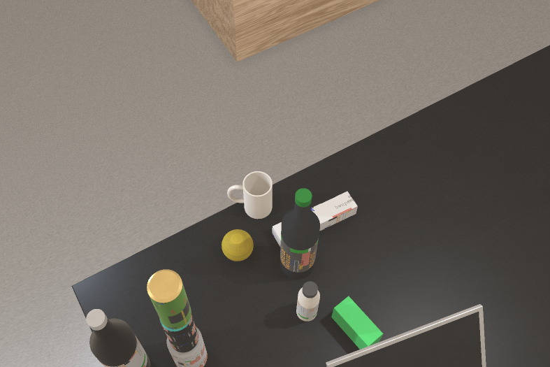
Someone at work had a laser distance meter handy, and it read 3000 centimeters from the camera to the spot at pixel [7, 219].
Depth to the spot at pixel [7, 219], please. I think there's been a mix-up: it looks like 229.6 centimeters, not 3000 centimeters.
